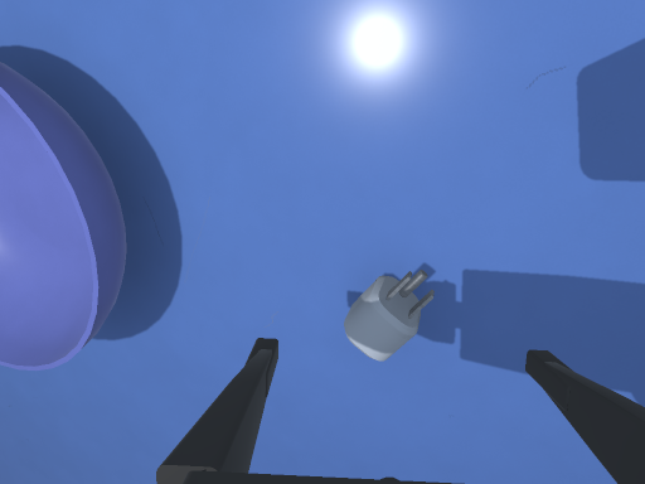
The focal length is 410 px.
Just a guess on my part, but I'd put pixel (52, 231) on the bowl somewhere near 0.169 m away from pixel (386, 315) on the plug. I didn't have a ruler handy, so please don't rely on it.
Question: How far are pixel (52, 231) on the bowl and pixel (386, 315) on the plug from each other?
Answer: 0.226 m.

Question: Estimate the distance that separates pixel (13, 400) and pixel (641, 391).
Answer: 0.467 m.

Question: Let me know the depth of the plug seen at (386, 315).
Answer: 0.178 m.

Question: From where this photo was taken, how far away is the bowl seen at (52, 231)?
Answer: 0.269 m.

